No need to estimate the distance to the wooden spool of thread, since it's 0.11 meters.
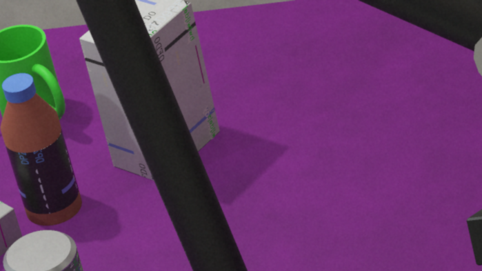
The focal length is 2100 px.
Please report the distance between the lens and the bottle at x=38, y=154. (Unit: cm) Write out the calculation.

Physical size ~ 5.6 cm
Edges: (9, 157), (64, 141)
Apparent size = sqrt((64 - 9)**2 + (157 - 141)**2) = 57 px
Depth = focal length * physical size / apparent size = 2100 * 5.6 / 57 = 206.3 cm
